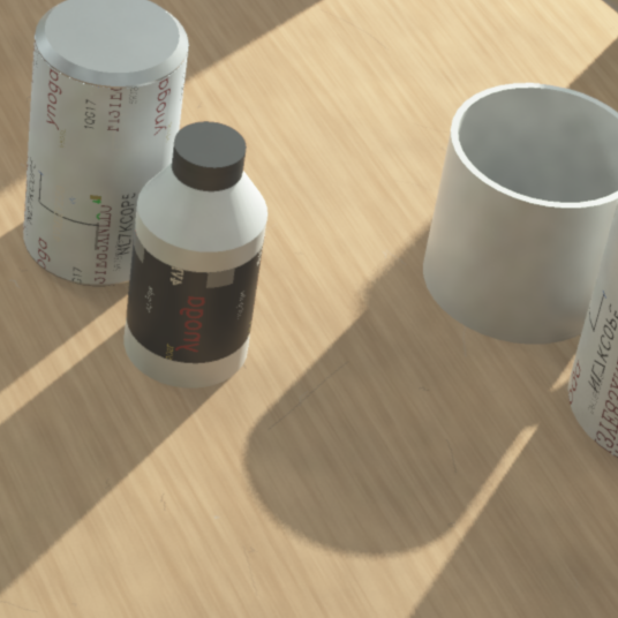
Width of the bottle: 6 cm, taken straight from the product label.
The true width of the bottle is 6 cm.
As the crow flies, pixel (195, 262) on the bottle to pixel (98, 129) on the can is 8 cm.
